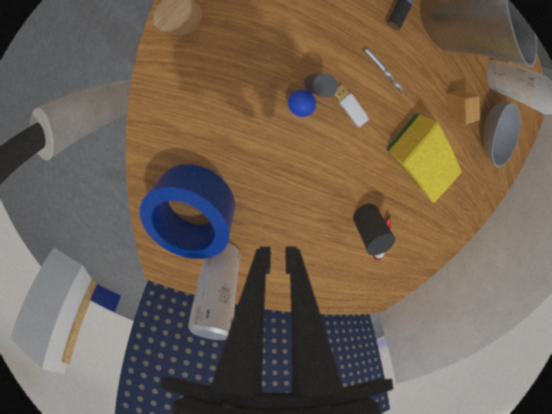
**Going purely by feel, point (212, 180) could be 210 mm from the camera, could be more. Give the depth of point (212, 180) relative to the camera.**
195 mm.

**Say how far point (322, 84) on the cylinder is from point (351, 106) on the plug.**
55 mm.

